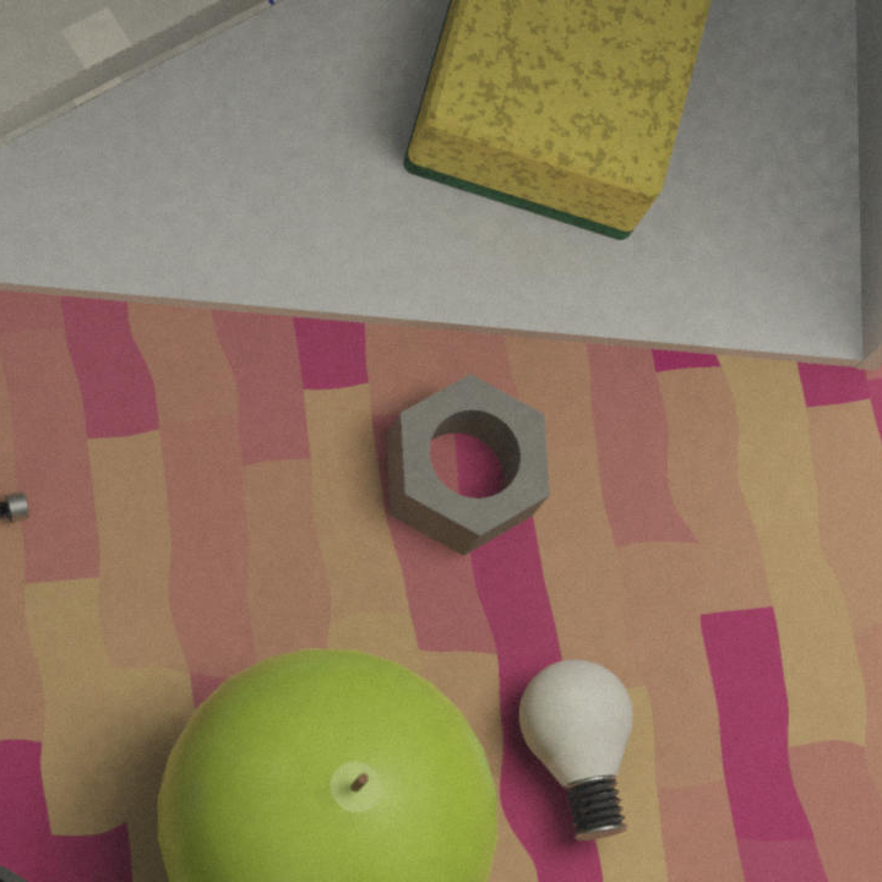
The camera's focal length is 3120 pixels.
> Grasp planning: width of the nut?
44 mm.
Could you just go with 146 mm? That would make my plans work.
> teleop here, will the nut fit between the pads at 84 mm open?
Yes.
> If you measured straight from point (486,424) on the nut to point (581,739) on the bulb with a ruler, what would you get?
91 mm.
